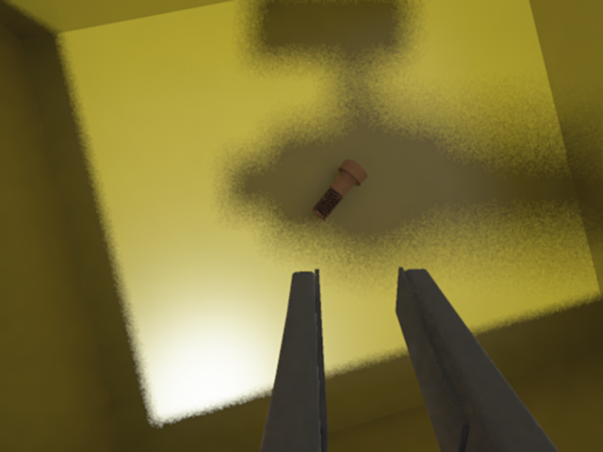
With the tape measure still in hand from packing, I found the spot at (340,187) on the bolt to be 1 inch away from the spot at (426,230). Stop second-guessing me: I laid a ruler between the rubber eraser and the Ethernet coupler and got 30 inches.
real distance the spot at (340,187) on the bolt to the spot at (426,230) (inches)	1
